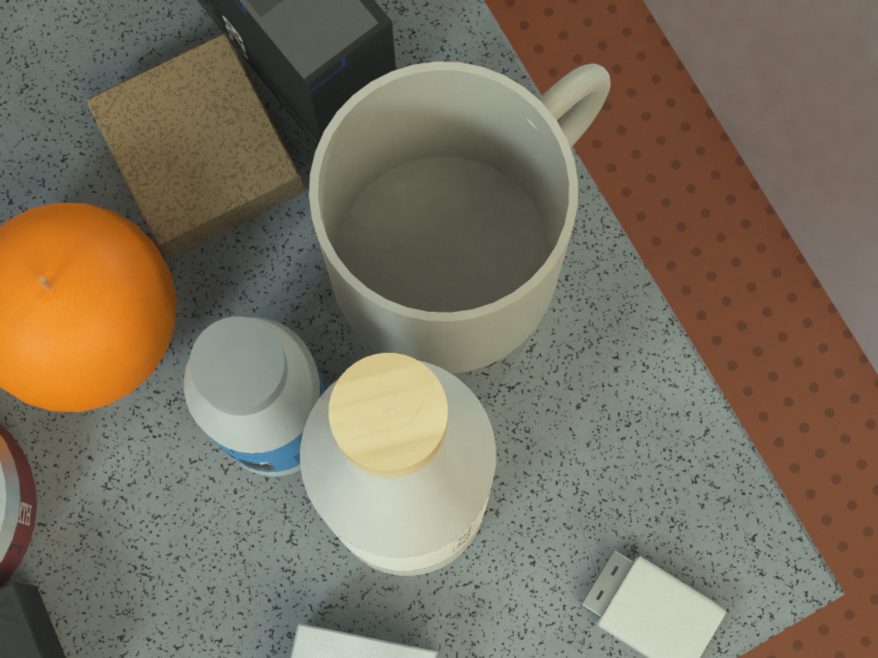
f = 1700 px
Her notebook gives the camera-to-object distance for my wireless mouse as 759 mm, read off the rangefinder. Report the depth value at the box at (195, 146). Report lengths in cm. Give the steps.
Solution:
Actual span: about 6.0 cm
Opposite edges: (125, 180), (266, 111)
Apparent span = sqrt((266 - 125)^2 + (180 - 111)^2) = 157 px
Depth = focal length * actual span / apparent span = 1700 * 6.0 / 157 = 65.0 cm
